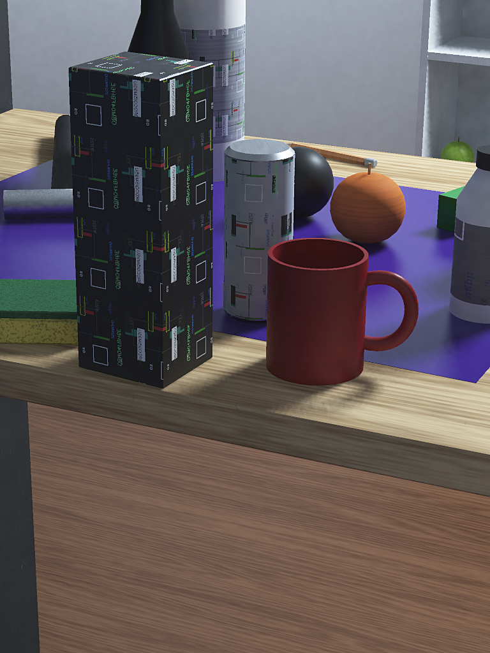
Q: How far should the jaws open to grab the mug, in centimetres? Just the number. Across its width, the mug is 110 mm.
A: 11
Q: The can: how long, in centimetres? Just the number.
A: 14.7
